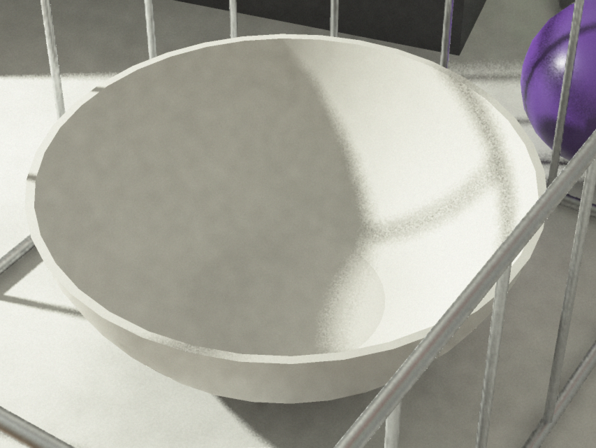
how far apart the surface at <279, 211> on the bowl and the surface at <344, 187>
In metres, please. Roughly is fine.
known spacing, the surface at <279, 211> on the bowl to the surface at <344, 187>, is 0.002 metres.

About 0.03 metres, going by the photo. Is 0.002 metres a typo?

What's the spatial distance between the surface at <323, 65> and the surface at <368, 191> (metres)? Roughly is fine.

0.05 metres

